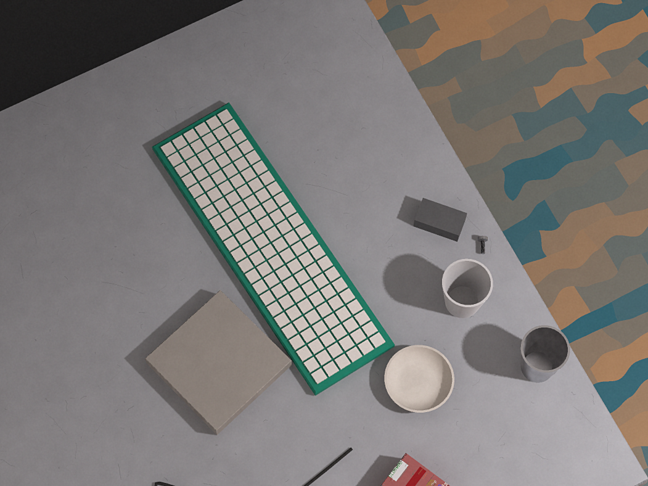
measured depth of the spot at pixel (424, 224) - 8.1 feet
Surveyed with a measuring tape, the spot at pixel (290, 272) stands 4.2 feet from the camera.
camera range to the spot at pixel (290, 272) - 4.2 feet
